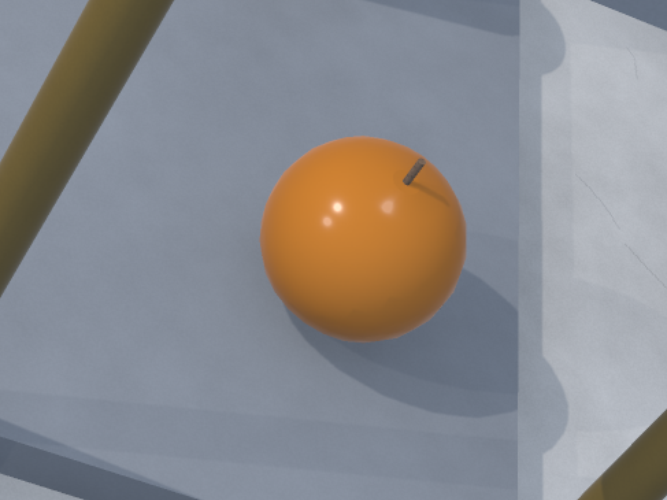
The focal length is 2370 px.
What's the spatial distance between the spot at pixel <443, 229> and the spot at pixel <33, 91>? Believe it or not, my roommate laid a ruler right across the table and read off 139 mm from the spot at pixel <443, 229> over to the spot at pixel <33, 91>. Straight line: 139 mm.
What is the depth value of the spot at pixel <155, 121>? It's 757 mm away.
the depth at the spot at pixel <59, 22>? 765 mm from the camera.
